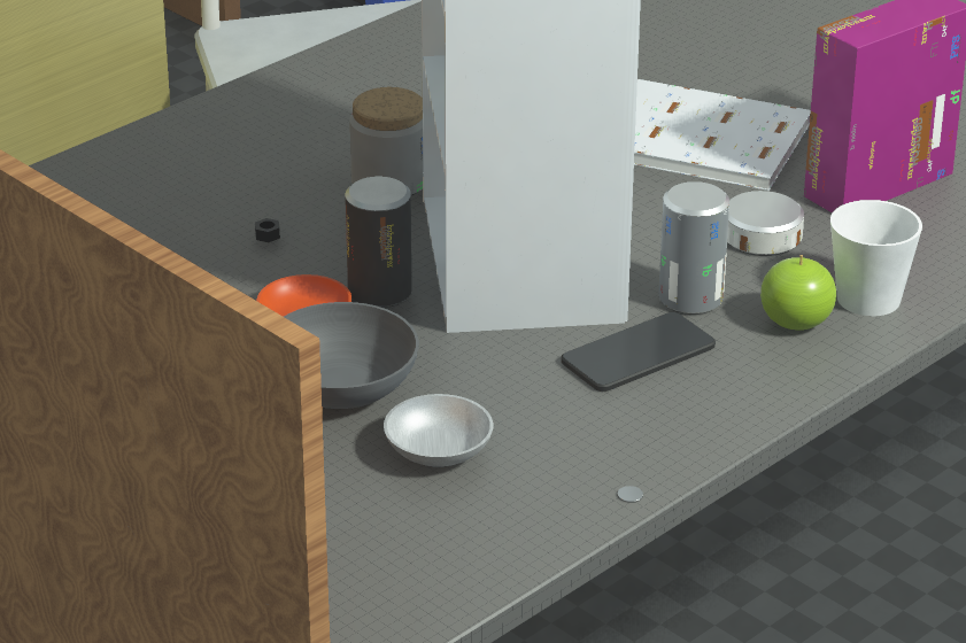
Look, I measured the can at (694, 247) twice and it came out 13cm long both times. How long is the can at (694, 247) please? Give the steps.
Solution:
Real span = 13.0 cm (as stated)
Answer: 13.0 cm
